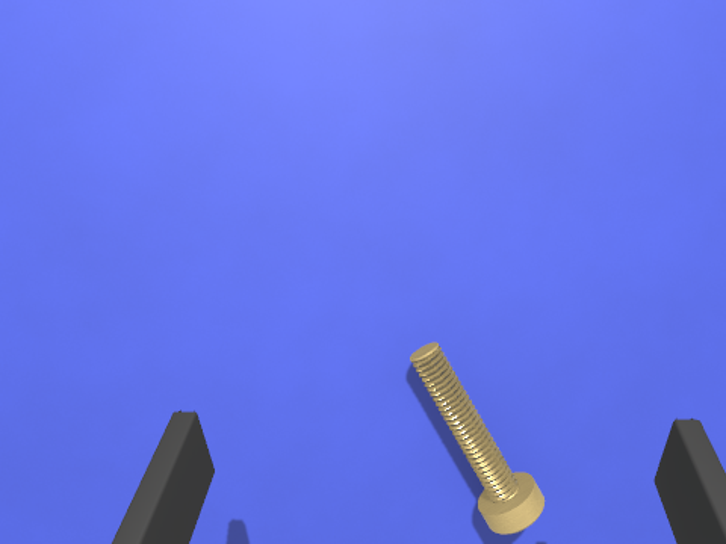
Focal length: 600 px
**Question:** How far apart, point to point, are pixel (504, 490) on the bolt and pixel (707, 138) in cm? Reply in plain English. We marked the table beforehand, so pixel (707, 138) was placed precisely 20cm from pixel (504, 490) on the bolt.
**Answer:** From what you told me, 20cm.

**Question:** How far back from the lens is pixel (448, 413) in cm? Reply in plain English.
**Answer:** 27.7cm from the camera.

